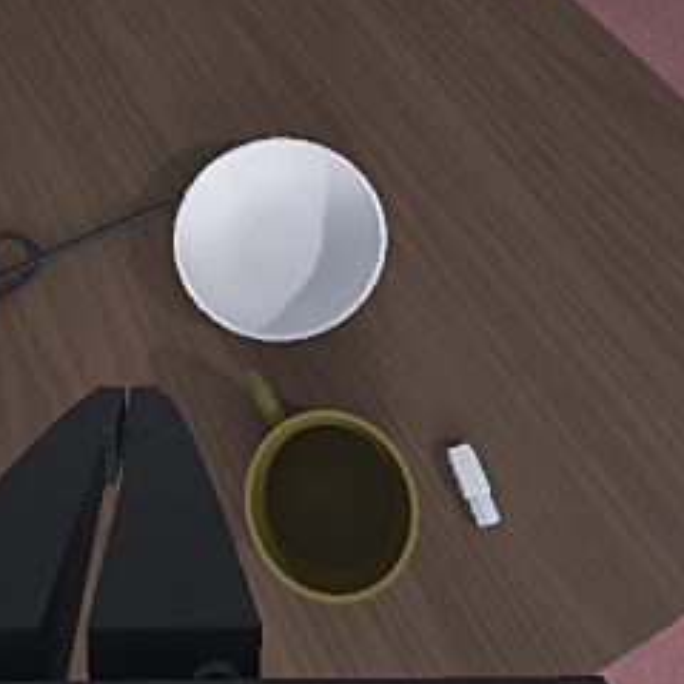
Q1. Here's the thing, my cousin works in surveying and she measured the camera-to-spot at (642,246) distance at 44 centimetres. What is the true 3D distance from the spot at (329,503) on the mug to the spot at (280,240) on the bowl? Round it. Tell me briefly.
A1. It comes to 16 centimetres.

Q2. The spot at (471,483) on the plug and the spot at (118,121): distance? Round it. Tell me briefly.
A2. I get 34 centimetres.

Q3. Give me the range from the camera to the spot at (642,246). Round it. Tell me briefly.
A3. You said it's 44 centimetres.

